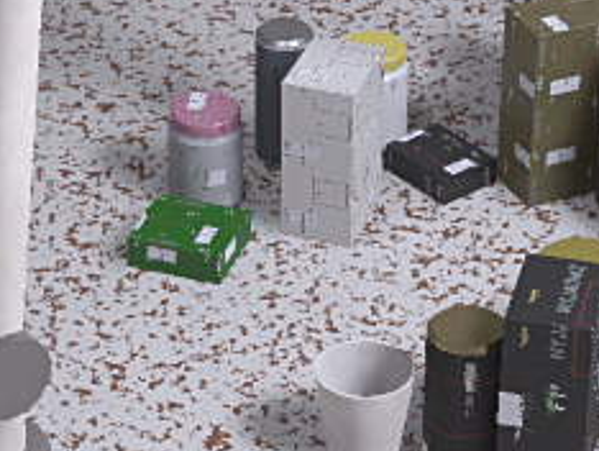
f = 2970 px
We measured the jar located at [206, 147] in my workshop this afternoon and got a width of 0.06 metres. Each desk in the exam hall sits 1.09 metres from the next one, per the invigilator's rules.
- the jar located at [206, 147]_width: 0.06 metres.
